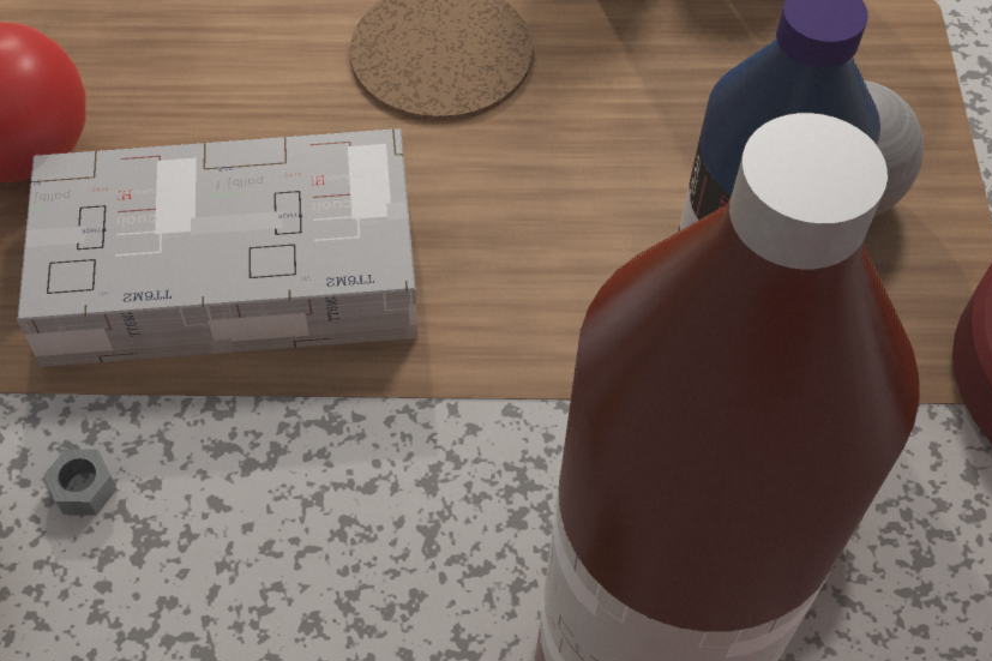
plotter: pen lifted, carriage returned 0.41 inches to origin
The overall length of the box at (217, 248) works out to 7 inches.
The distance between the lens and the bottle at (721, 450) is 12.5 inches.
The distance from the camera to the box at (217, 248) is 24.1 inches.
